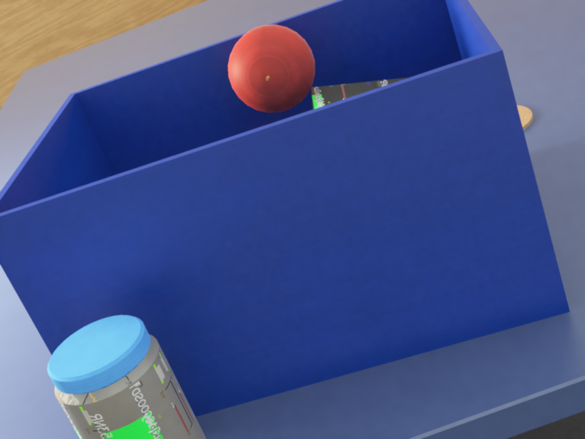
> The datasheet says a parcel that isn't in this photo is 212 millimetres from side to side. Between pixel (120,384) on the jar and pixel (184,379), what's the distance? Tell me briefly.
Looks like 128 millimetres.
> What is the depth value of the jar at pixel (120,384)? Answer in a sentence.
It's roughly 615 millimetres from the lens.
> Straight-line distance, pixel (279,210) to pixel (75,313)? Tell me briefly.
Just about 185 millimetres.
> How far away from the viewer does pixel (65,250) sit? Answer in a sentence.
It's about 687 millimetres away.
